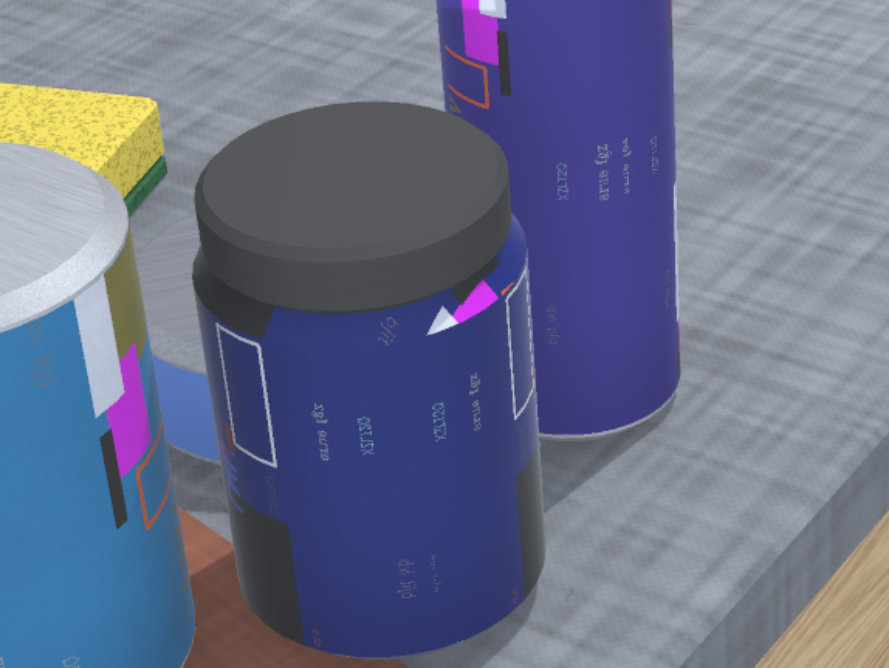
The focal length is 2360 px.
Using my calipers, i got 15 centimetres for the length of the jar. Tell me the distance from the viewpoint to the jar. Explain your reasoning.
Actual size = 15.0 cm (as stated)
Edges: (335, 103), (419, 655)
Size in pixels = sqrt((419 - 335)^2 + (655 - 103)^2) = 558 px
Depth = focal length * actual size / size in pixels = 2360 * 15.0 / 558 = 63.4 cm
